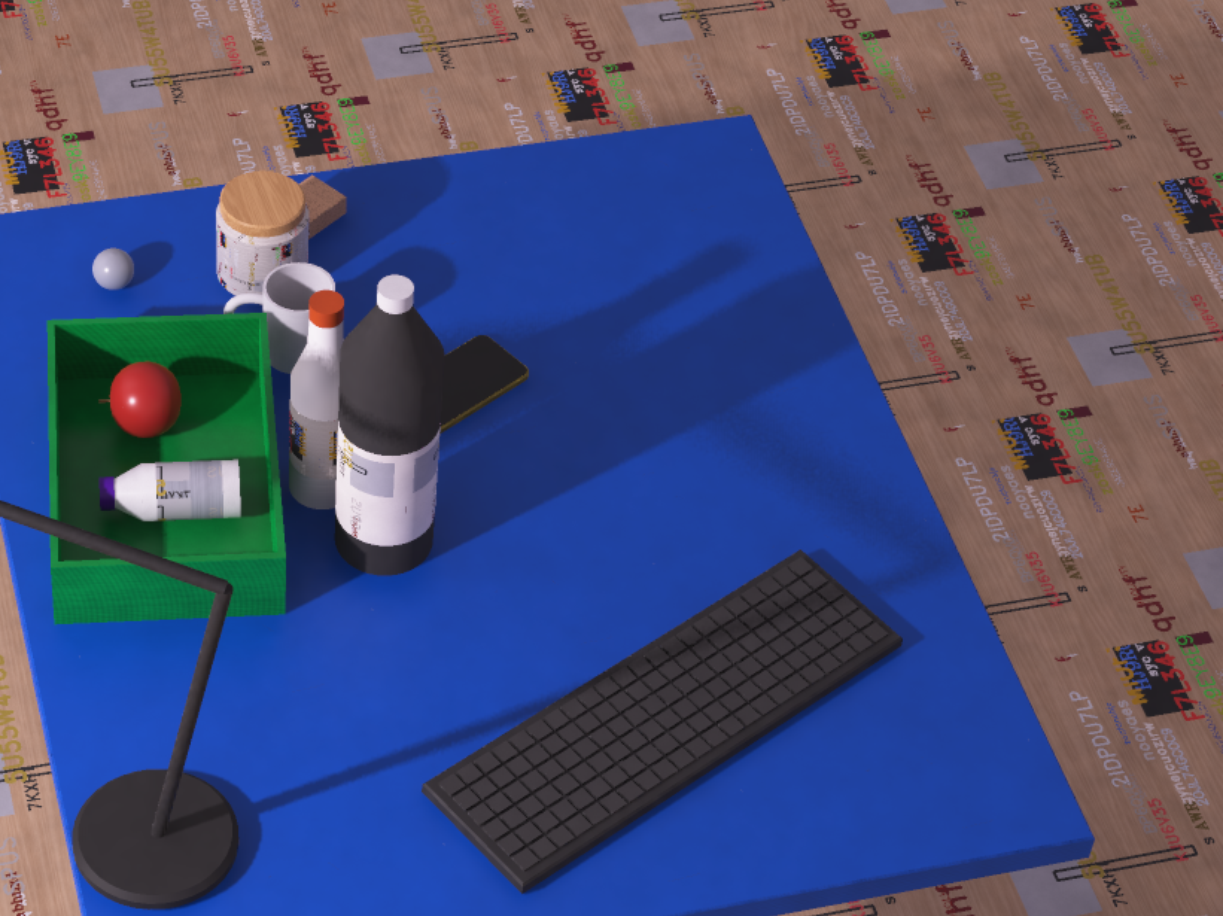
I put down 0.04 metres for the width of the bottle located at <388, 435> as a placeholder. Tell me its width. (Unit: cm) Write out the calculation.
Depth ≈ 269.6 cm
Opposite edges: (339, 424), (440, 427)
Apparent size = √((440 − 339)² + (427 − 424)²) = 101 px
Focal length ≈ 3180 px
True size = depth × apparent size ÷ focal length = 269.6 × 101 ÷ 3180 = 8.6 cm
